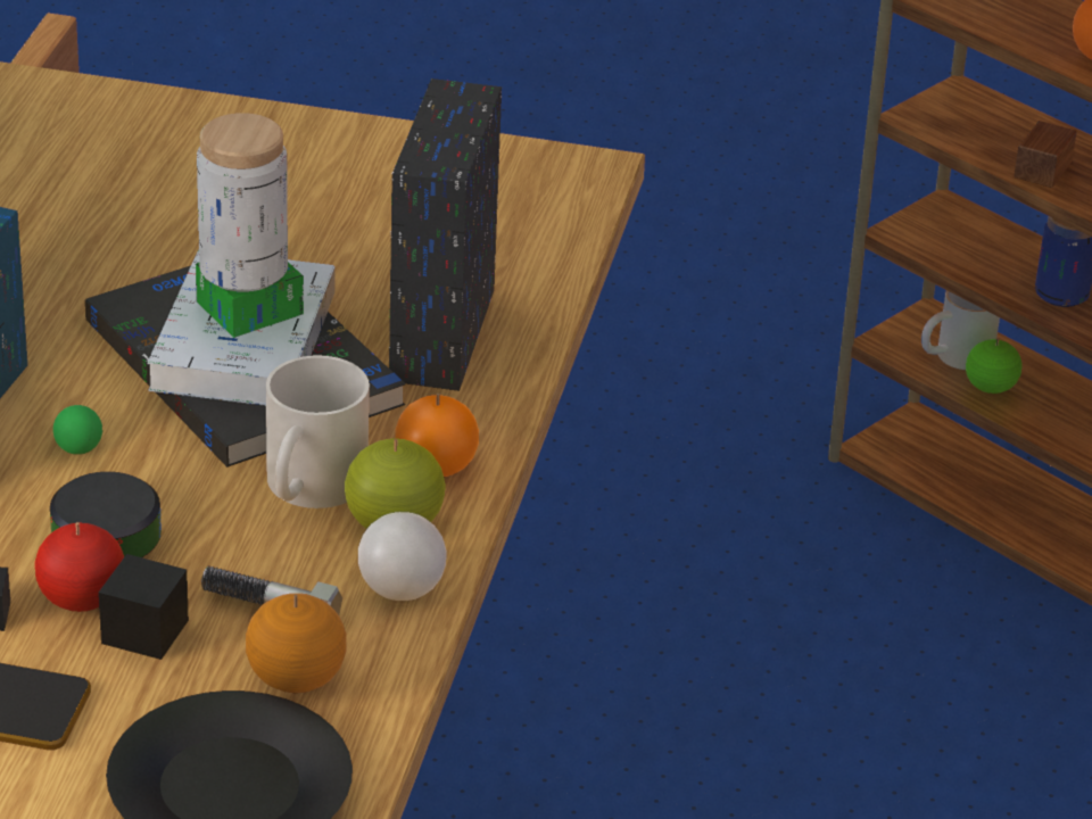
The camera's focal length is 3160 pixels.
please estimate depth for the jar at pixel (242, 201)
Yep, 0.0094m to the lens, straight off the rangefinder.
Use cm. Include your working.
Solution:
0.0094m can't be right, so I'll go by the picture.
Physical size ≈ 14.3 cm
Opposite edges: (240, 113), (245, 290)
Size in the image = √((245 - 240)² + (290 - 113)²) = 177 px
Distance from the camera = focal length · physical size / size in the image = 3160 · 14.3 / 177 = 255.3 cm
